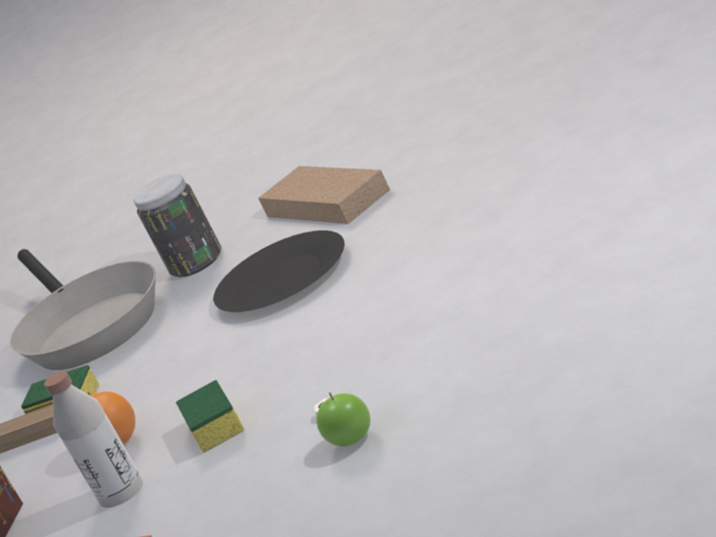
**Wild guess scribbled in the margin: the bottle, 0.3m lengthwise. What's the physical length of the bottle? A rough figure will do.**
0.2m

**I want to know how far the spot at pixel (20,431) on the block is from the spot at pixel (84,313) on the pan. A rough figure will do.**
0.4m

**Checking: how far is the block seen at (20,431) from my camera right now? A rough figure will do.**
2.5m

